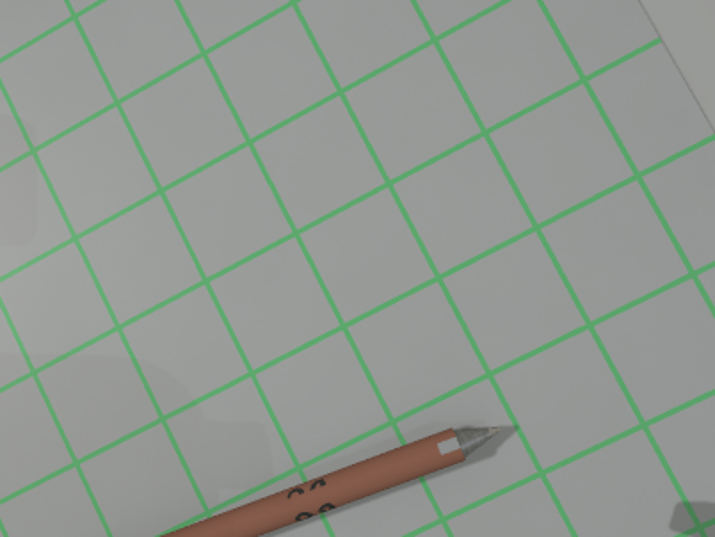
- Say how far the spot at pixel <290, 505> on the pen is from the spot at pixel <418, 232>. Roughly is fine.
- 8 cm
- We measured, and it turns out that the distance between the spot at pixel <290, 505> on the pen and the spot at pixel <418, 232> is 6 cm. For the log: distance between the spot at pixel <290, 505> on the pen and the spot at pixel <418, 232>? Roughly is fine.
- 6 cm
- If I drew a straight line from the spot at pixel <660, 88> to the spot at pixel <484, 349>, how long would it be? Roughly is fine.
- 6 cm
